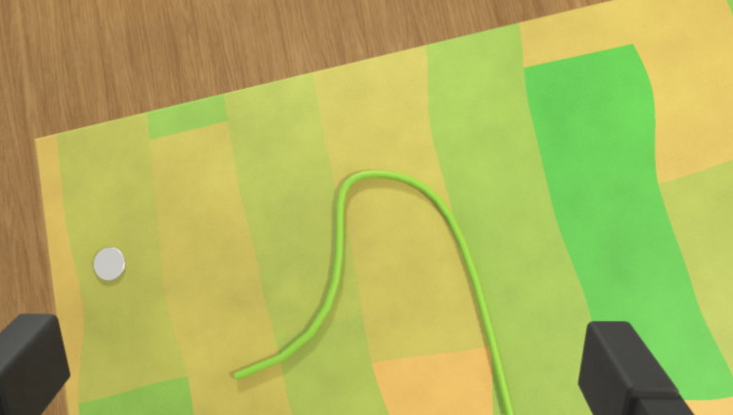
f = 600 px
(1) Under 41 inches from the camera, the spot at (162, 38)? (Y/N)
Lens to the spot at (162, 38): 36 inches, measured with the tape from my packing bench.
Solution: Y
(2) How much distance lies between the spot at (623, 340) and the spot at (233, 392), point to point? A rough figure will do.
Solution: 9 inches
